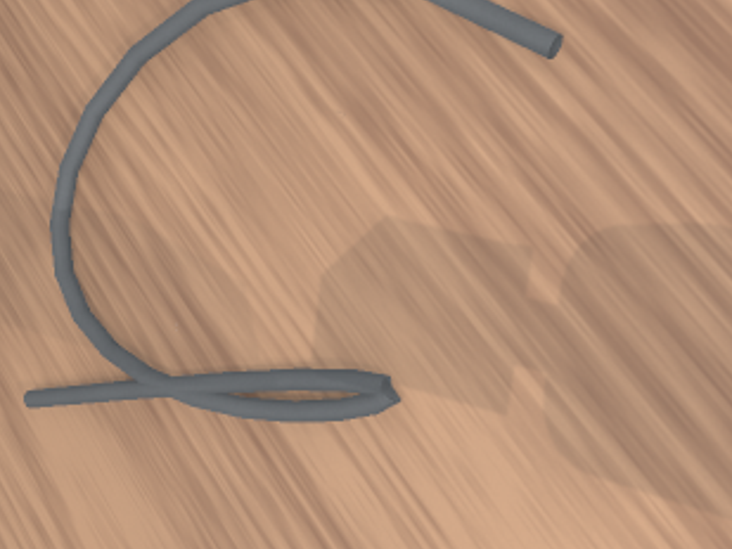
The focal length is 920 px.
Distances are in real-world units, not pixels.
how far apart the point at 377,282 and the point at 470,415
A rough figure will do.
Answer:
The distance is about 4 centimetres.
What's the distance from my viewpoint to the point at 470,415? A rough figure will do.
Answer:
Approximately 20 centimetres.
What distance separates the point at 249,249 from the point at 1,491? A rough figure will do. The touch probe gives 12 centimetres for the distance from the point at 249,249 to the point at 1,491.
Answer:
12 centimetres
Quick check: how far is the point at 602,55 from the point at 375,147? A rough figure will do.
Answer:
I get 6 centimetres.
